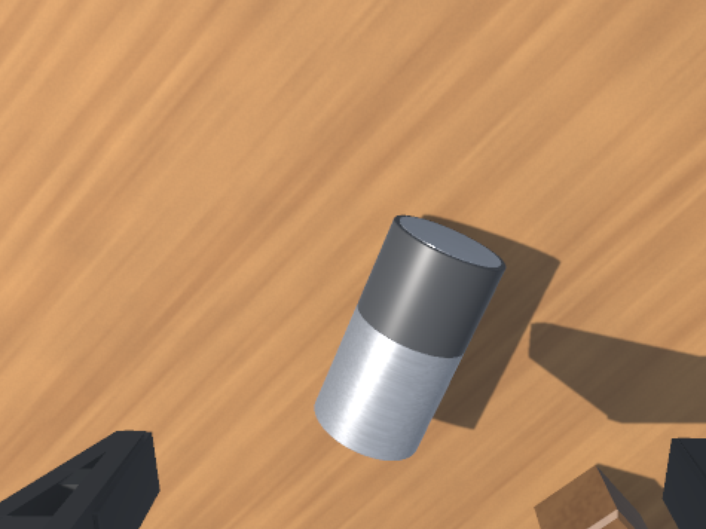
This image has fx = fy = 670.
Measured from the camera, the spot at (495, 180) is 190 millimetres away.
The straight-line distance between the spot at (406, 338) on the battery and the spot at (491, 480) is 79 millimetres.
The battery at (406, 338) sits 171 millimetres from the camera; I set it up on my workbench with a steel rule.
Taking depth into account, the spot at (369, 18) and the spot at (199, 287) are 93 millimetres apart.
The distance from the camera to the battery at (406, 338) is 171 millimetres.
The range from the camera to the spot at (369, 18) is 180 millimetres.
